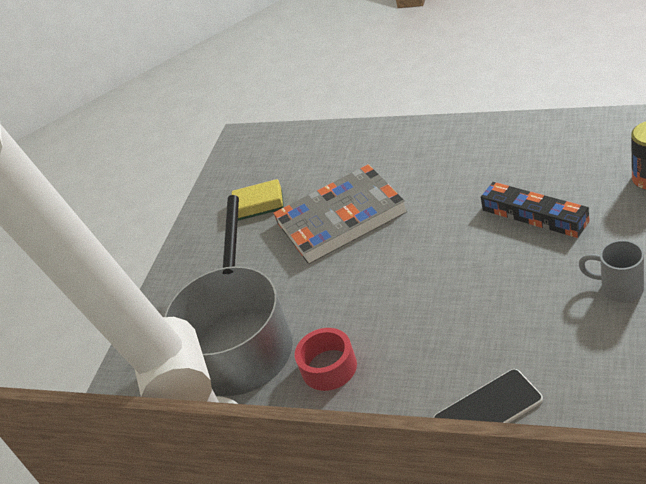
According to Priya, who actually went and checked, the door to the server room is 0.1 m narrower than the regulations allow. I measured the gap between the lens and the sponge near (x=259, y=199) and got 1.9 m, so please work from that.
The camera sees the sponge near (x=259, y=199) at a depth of 1.9 m.
